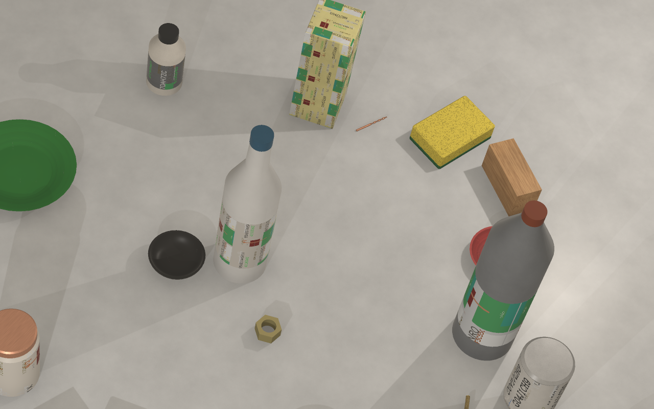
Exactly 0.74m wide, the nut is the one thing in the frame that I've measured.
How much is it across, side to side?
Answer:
About 0.04m, going by the photo. Is 0.74m a typo?
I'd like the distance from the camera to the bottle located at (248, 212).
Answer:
Approx. 2.17m
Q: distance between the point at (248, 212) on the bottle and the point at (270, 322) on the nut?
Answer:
Approx. 0.19m
